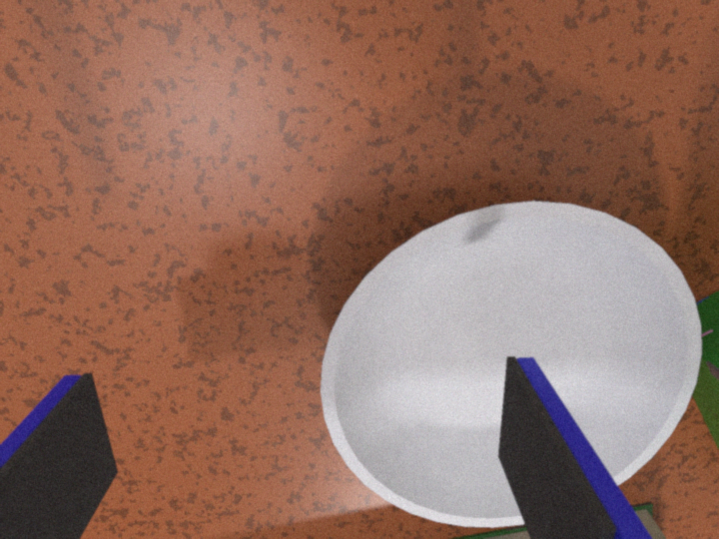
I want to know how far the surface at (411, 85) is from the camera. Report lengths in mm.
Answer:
105mm.
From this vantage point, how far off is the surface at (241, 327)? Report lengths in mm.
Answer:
125mm.
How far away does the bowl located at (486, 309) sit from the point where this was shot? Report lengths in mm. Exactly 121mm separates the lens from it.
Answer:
121mm.
